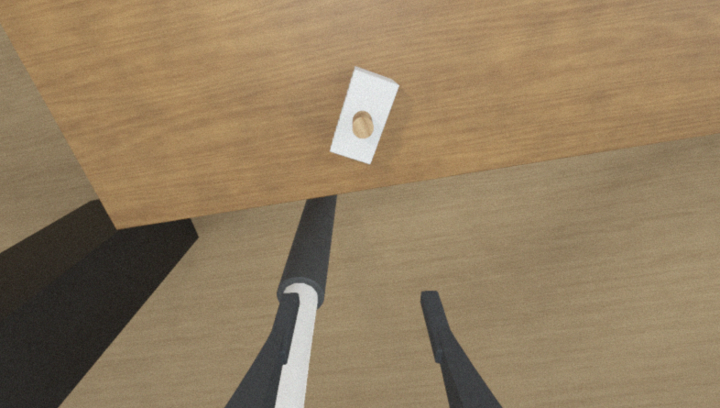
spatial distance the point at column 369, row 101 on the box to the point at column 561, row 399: 93.4 inches
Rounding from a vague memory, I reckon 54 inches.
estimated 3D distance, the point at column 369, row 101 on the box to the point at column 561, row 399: 93.4 inches
